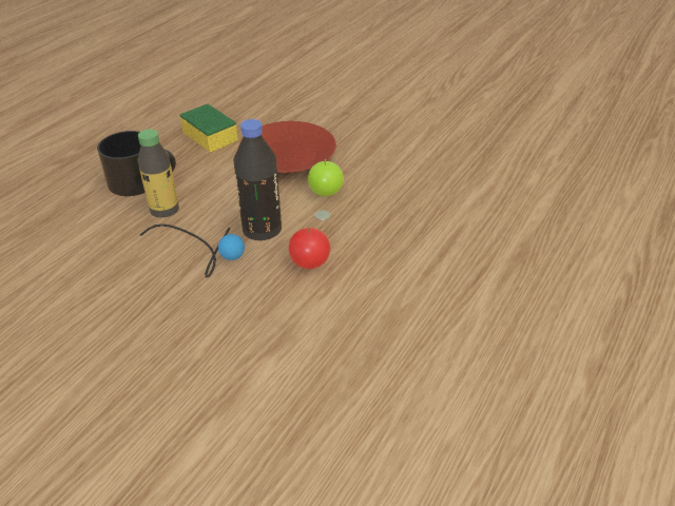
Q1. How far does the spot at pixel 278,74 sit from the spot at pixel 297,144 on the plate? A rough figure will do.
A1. 31 cm

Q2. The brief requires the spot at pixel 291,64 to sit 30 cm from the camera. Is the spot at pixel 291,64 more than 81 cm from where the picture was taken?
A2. yep

